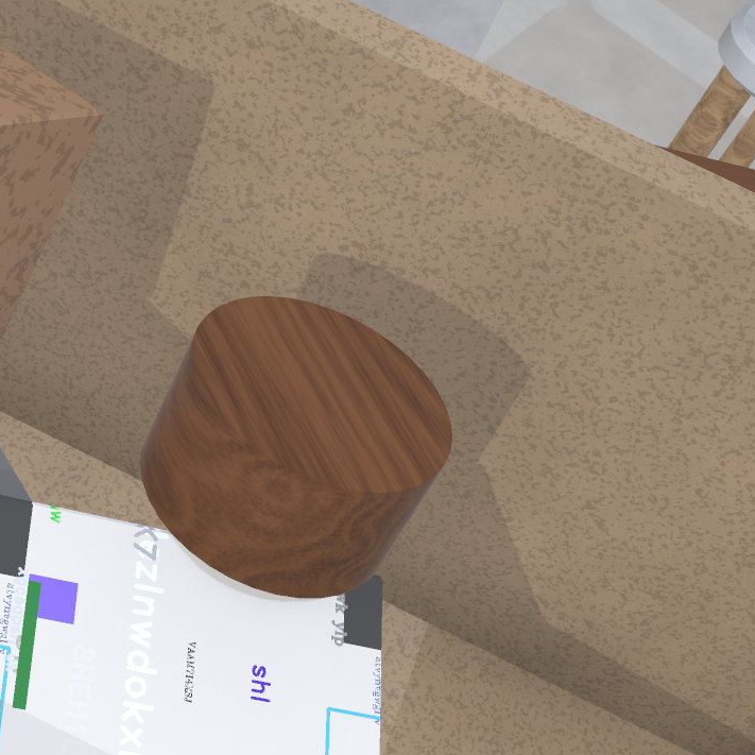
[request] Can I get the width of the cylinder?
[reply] Somewhere near 51 millimeters.
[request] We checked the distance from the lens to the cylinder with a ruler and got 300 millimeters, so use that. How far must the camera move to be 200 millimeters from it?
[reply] That would be 100 millimeters.
